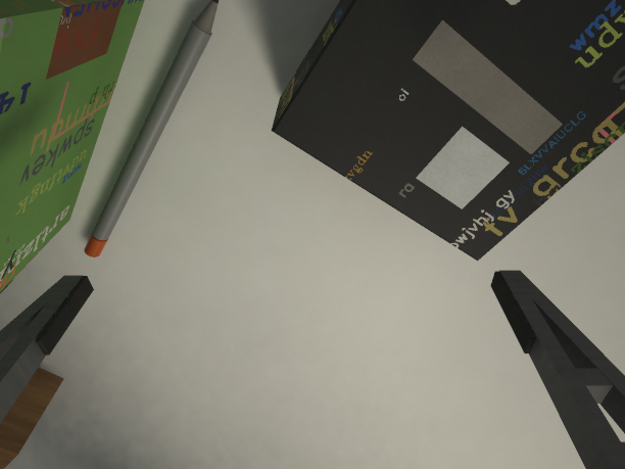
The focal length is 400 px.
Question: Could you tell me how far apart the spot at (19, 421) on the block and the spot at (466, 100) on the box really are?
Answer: 276 mm

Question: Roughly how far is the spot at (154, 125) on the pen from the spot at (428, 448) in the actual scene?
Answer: 290 mm

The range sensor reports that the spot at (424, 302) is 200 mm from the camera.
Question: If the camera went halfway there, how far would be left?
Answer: 100 mm

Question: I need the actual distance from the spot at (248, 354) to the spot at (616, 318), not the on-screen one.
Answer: 195 mm

